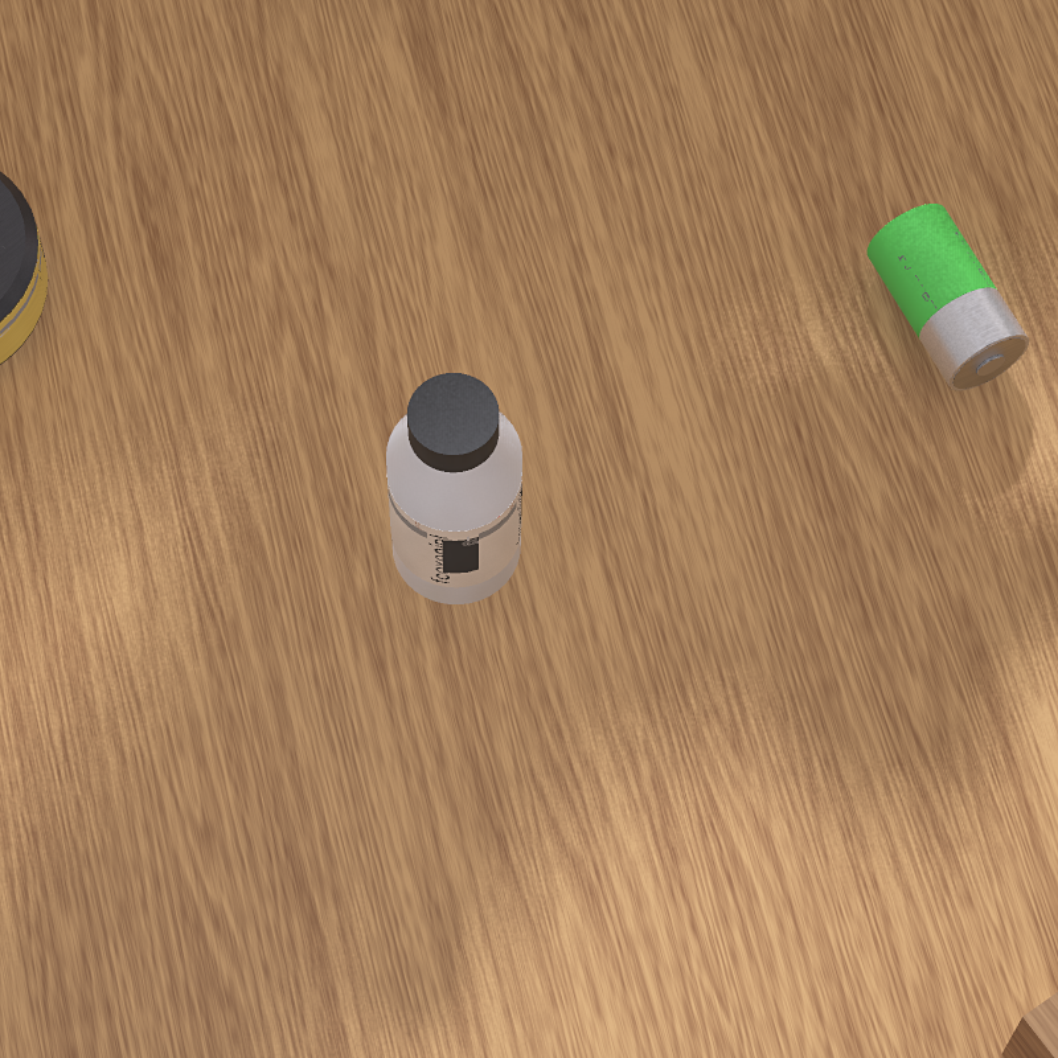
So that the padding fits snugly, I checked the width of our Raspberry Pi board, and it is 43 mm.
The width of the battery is 32 mm.
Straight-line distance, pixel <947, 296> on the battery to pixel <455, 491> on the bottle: 208 mm.
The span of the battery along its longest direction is 67 mm.
